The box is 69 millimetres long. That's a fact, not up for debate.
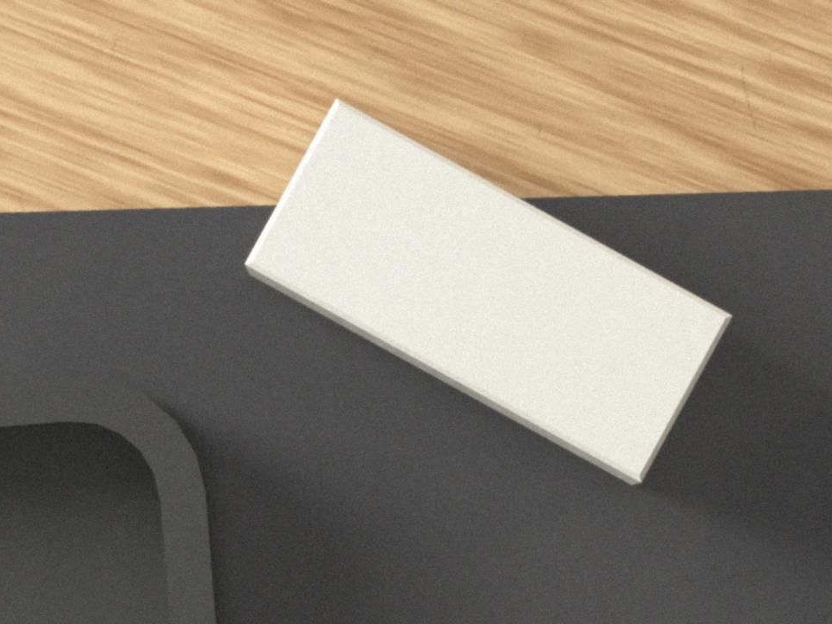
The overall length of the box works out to 69 millimetres.
